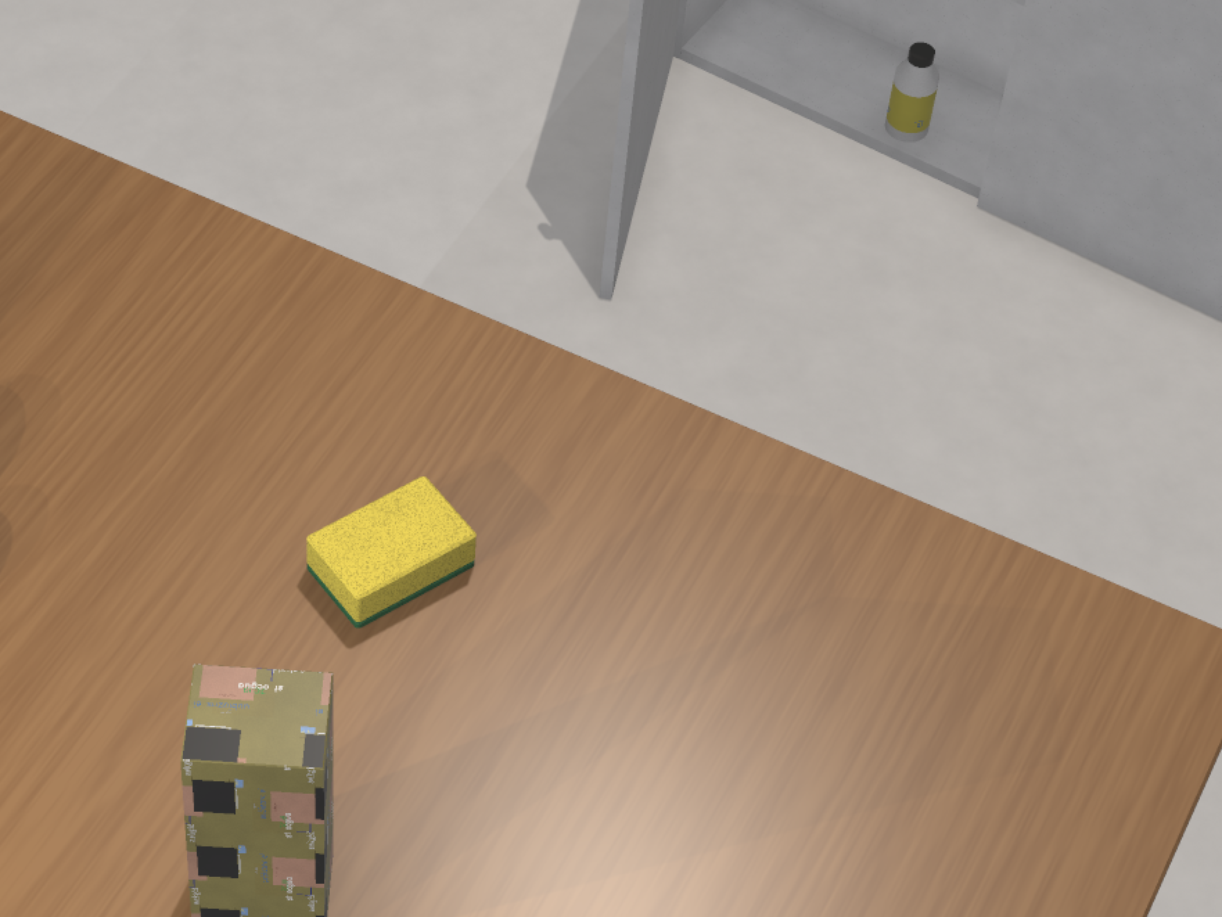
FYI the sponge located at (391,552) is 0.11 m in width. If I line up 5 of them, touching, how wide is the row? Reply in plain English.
That would be 0.55 m.

